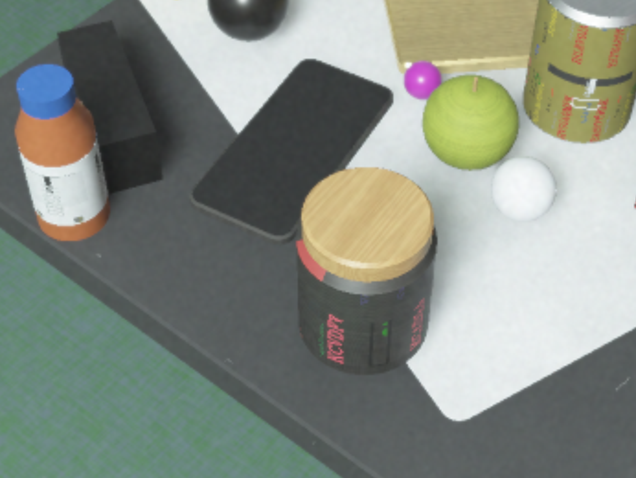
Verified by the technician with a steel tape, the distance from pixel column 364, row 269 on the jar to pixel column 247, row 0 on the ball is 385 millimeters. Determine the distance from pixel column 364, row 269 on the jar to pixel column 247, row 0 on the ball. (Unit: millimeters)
385 millimeters.
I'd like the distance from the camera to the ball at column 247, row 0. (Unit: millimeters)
1152 millimeters.
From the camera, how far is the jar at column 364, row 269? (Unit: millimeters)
868 millimeters.
